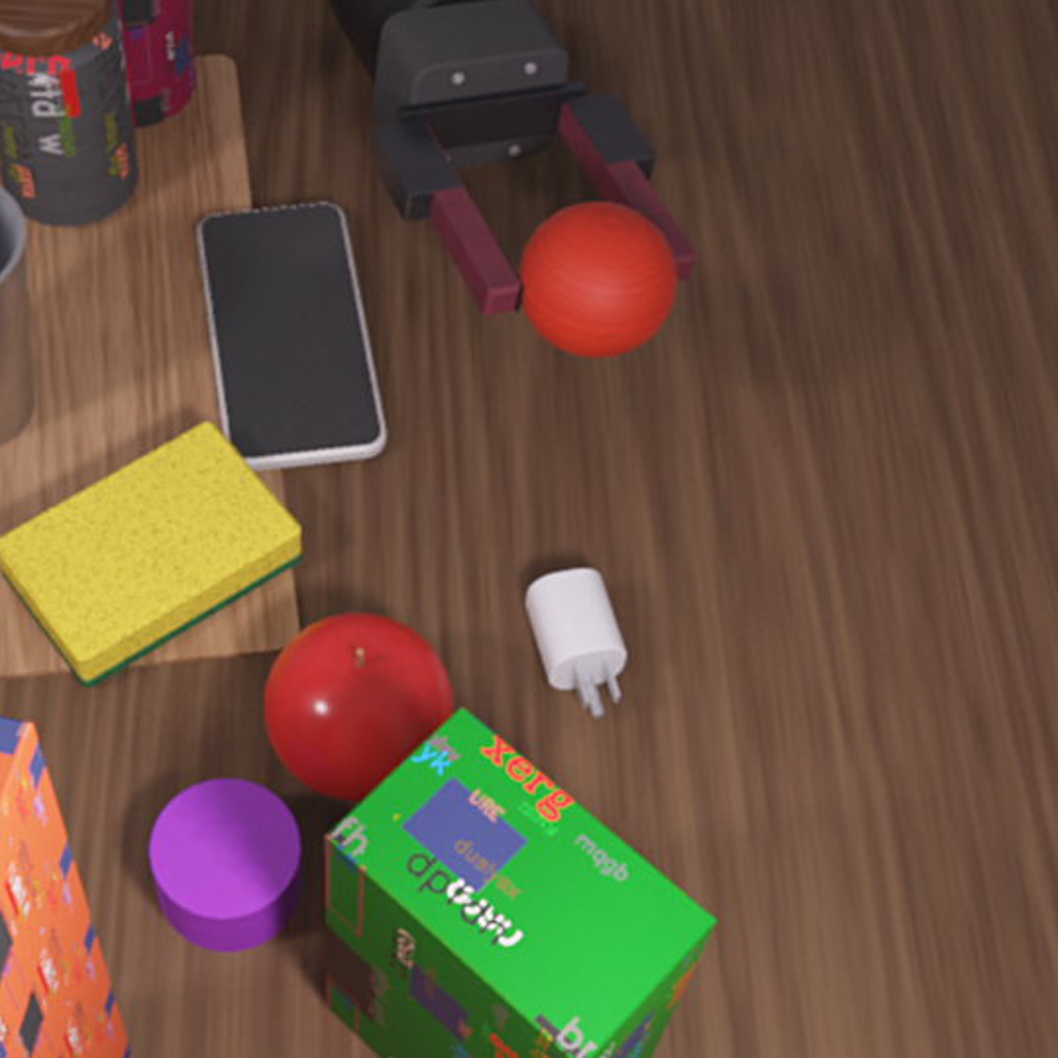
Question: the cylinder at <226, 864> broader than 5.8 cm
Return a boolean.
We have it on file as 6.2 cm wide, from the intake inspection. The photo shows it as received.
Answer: true

